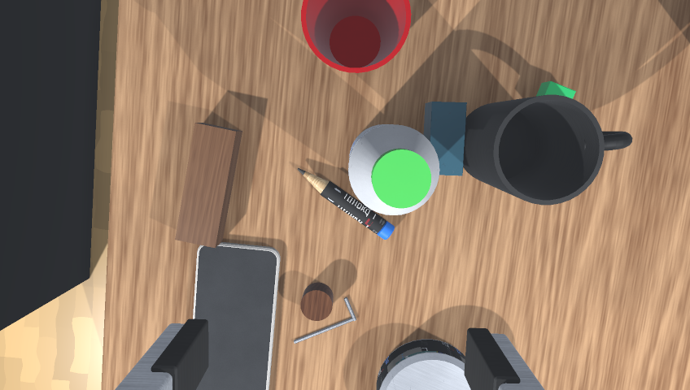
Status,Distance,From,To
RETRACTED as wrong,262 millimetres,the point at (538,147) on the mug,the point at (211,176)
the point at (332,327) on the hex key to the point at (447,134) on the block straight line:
187 millimetres
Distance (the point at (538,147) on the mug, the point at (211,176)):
257 millimetres
